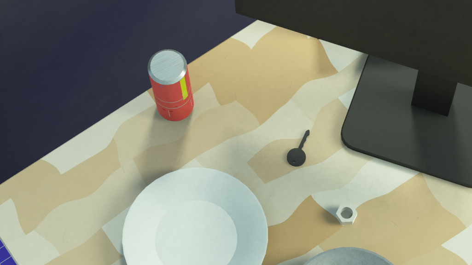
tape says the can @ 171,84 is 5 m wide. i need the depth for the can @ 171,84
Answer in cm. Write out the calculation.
5 m can't be right, so I'll go by the picture.
True size ≈ 5.2 cm
Edges: (152, 89), (190, 80)
Apparent size = √((190 − 152)² + (89 − 80)²) = 39 px
Focal length ≈ 1250 px
Depth = focal length × true size / apparent size = 1250 × 5.2 / 39 = 166.7 cm
